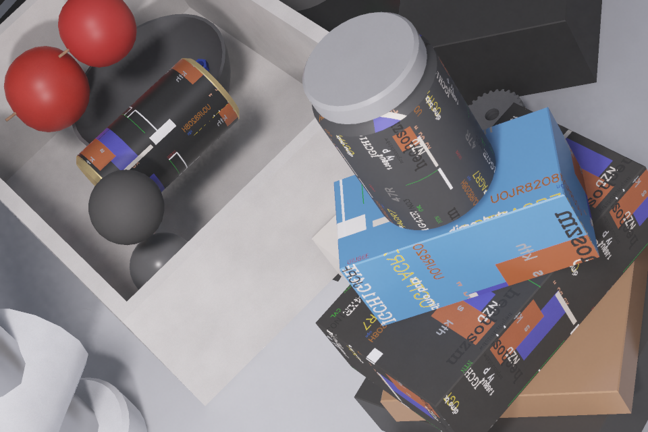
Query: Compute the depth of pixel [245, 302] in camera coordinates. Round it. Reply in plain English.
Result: It's 121 centimeters away.
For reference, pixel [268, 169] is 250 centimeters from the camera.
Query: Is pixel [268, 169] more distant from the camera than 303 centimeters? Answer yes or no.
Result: No
